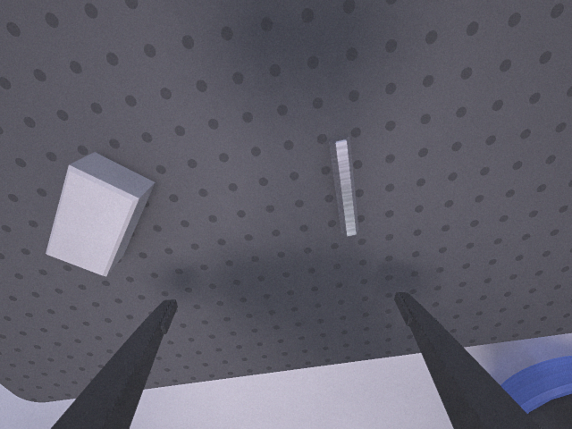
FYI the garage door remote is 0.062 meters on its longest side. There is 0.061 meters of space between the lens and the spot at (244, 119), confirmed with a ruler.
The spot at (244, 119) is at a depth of 0.061 meters.
